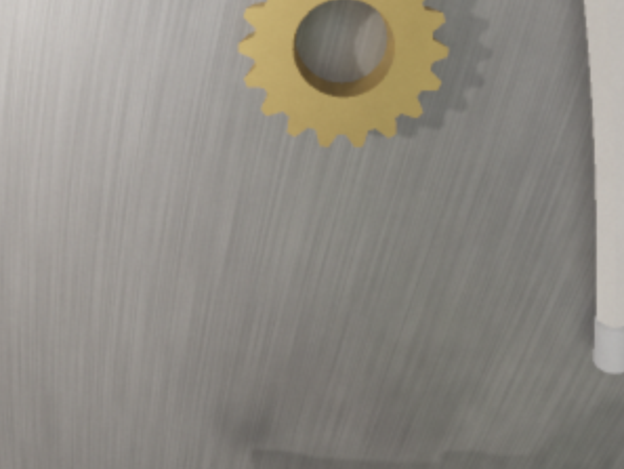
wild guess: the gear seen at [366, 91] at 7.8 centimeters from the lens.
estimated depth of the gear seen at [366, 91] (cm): 9.9
